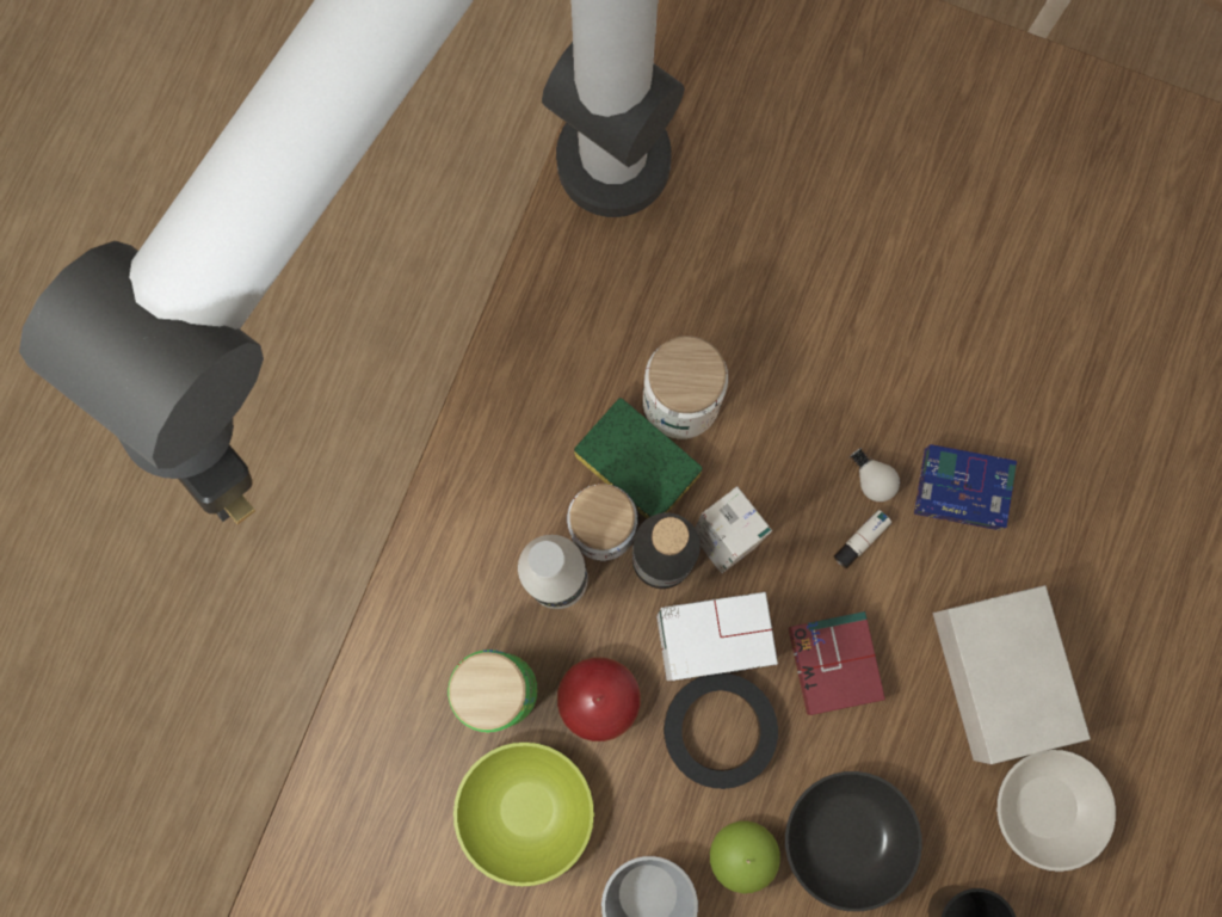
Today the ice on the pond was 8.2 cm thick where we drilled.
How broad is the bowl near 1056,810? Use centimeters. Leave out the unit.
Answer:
11
